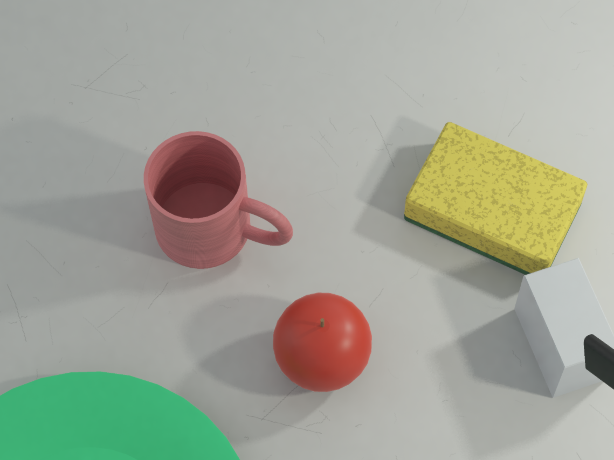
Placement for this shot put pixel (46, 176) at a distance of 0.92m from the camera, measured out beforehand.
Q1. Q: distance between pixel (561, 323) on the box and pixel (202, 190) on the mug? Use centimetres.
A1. roughly 21.4 cm

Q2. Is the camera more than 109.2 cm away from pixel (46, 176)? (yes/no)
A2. no

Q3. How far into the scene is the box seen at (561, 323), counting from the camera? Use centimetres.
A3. roughly 83 cm

